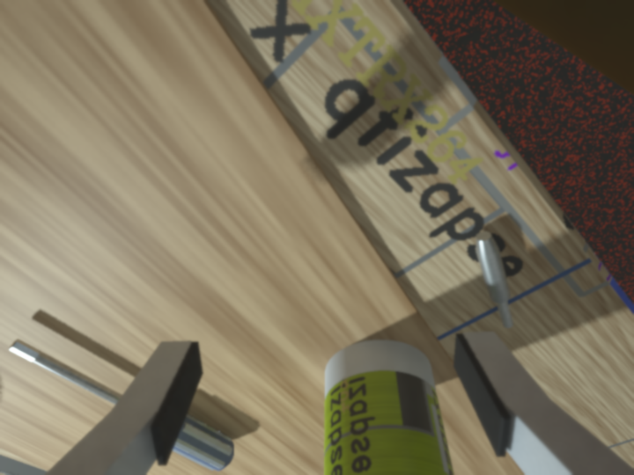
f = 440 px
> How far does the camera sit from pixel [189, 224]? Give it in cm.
about 14.8 cm
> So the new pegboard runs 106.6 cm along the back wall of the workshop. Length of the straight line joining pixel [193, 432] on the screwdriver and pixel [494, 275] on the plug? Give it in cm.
about 15.9 cm
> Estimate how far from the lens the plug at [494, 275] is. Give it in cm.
about 15.3 cm
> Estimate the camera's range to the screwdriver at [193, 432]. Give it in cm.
about 21.4 cm
